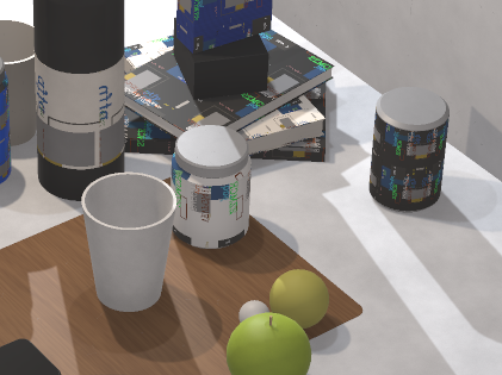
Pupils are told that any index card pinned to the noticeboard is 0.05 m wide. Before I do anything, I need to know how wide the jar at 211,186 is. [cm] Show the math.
Depth ≈ 223.7 cm
Edge pixels: (171, 185), (249, 188)
Size in pixels = √((249 - 171)² + (188 - 185)²) = 78 px
Focal length ≈ 2300 px
Actual size = depth · size in pixels / focal length = 223.7 · 78 / 2300 = 7.6 cm
